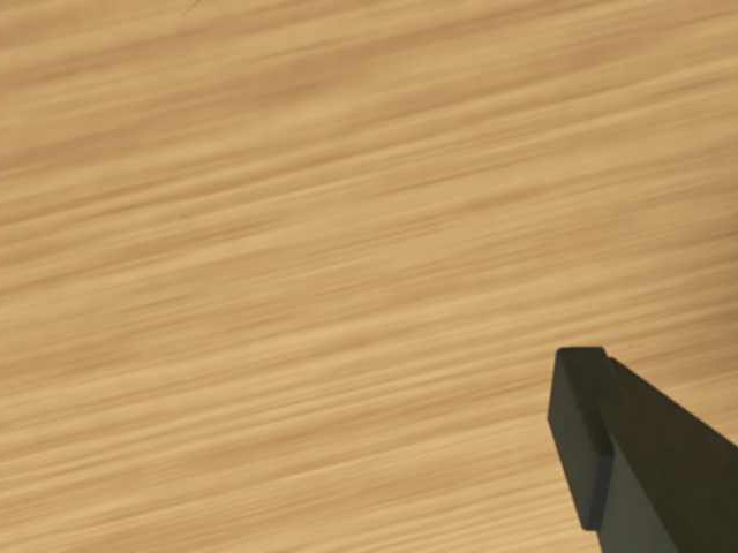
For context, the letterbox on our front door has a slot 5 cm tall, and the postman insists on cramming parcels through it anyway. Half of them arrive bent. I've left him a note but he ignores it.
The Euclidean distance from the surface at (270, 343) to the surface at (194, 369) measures 1.9 cm.
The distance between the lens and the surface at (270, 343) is 21.9 cm.
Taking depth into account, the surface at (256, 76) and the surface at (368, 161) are 3.1 cm apart.
